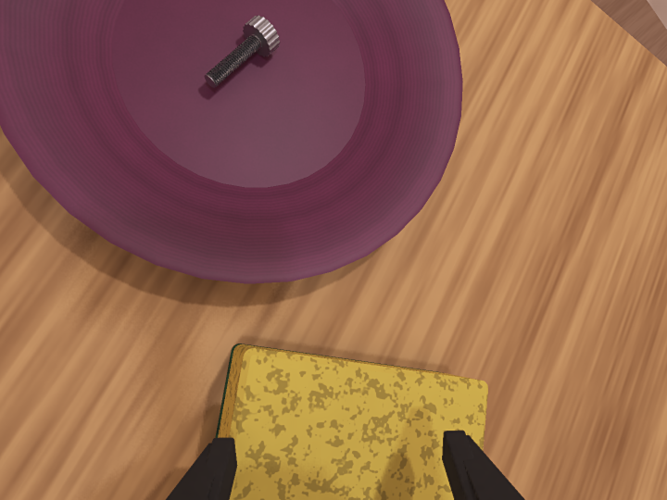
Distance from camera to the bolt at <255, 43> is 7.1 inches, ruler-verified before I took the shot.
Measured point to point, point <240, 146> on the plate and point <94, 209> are 2.2 inches apart.
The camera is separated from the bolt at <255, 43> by 7.1 inches.
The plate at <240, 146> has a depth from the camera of 7.2 inches.
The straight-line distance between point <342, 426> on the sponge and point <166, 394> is 2.4 inches.
